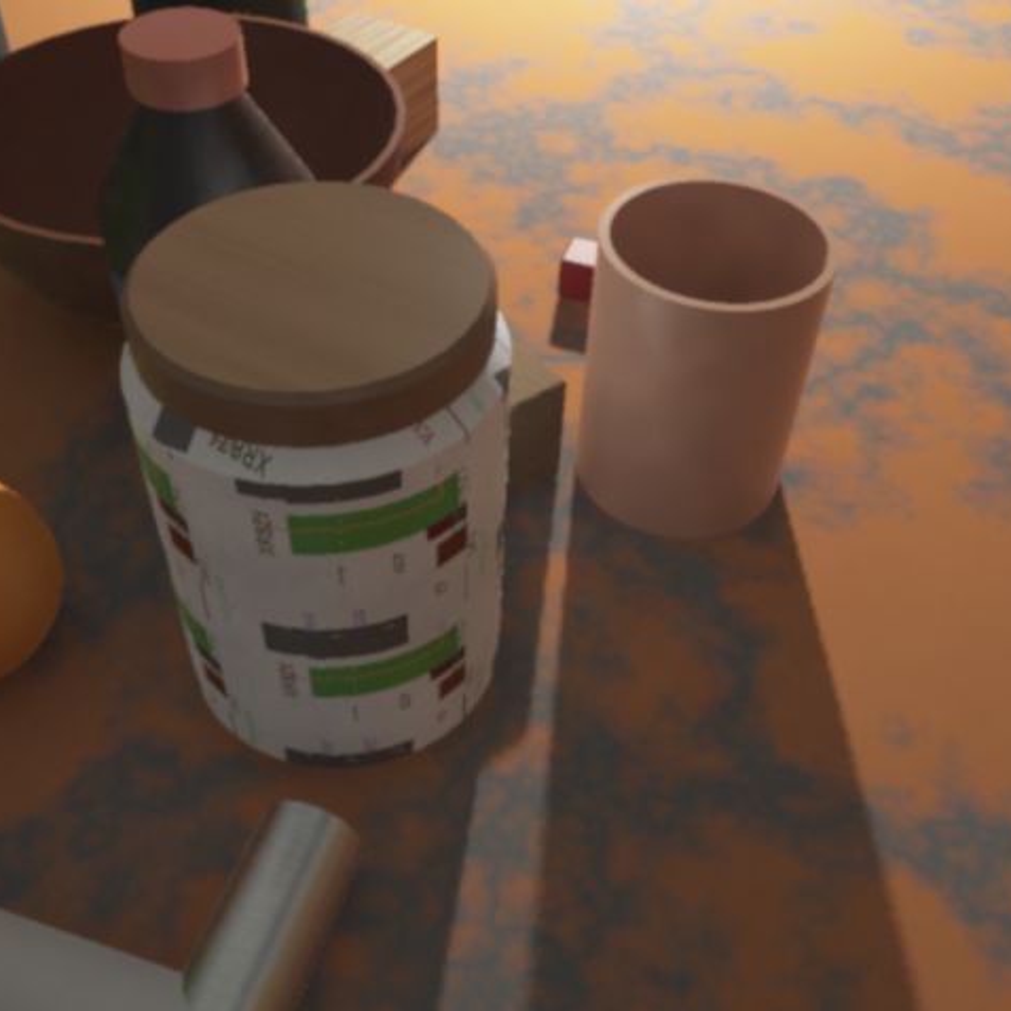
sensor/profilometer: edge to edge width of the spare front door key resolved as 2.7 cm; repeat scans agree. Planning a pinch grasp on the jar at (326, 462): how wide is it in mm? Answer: 81 mm
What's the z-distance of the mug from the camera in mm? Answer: 336 mm
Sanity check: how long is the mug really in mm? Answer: 113 mm
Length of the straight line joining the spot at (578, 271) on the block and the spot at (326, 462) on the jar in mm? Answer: 247 mm
